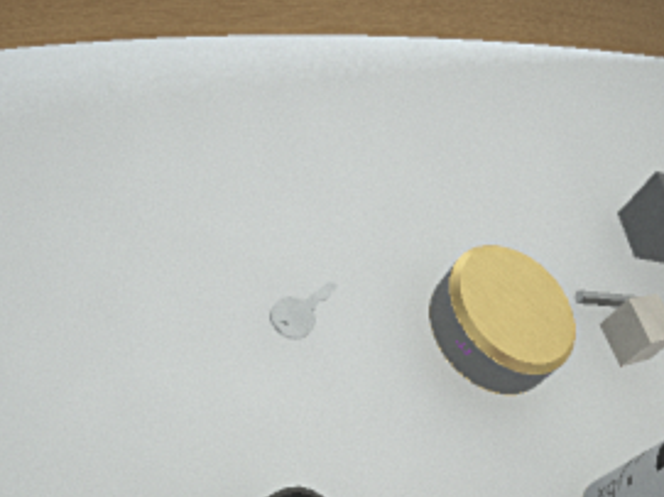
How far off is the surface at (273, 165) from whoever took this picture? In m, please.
0.45 m

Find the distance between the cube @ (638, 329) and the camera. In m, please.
0.44 m

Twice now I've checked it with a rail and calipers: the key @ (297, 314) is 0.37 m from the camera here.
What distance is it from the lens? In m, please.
0.37 m

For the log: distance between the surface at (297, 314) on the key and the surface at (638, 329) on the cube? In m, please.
0.21 m

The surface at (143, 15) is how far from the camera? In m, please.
1.64 m

